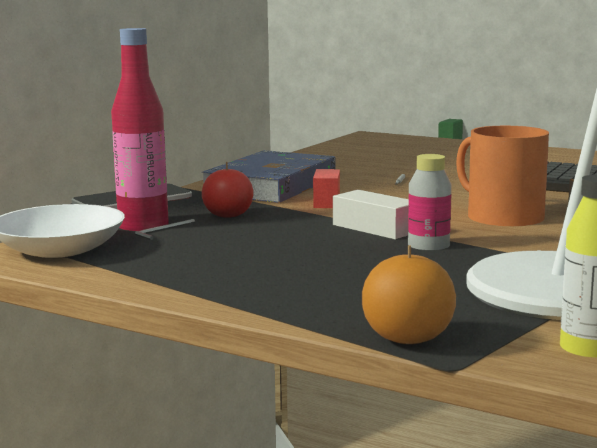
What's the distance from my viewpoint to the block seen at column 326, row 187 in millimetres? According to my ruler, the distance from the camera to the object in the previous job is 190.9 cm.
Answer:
1257 mm
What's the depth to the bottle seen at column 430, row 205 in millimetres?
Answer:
1056 mm
